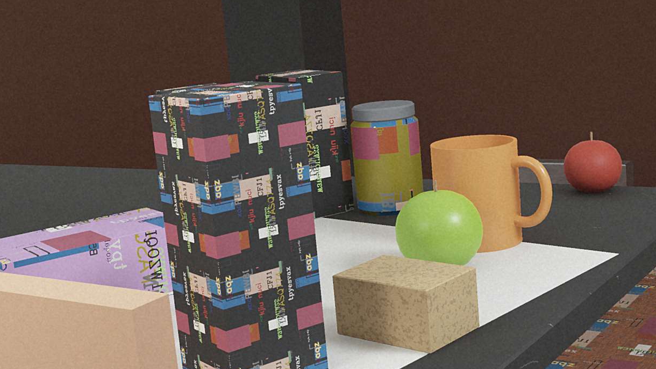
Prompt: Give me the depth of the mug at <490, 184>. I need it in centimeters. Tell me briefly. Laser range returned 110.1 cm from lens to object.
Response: 110.1 cm, going by the figure you gave.

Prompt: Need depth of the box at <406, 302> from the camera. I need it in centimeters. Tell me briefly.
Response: Depth: 83.7 cm.

